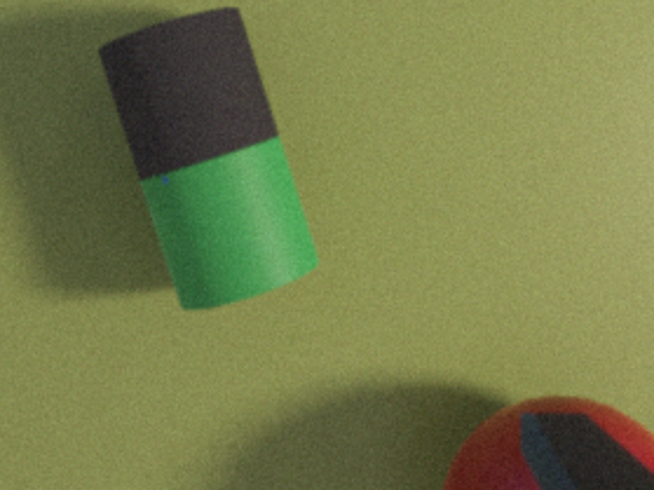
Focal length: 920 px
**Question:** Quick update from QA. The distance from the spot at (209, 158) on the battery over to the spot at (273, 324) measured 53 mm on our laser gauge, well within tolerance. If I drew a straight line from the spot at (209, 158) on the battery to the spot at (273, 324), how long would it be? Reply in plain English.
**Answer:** I get 53 mm.

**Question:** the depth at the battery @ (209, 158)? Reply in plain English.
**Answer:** The depth is 183 mm.

